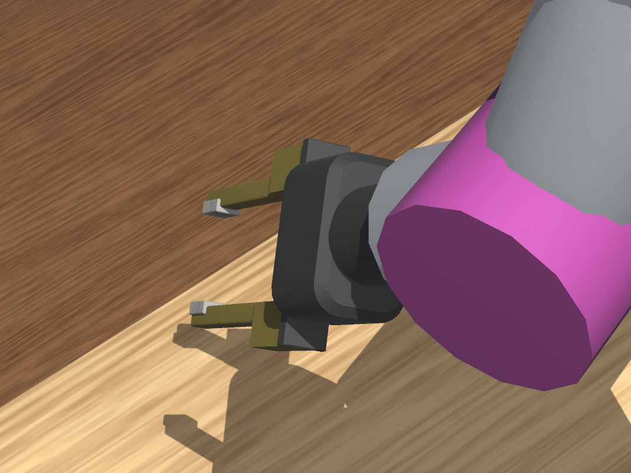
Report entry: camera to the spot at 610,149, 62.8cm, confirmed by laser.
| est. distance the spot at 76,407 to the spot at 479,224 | 71.5cm. |
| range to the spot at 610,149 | 62.8cm. |
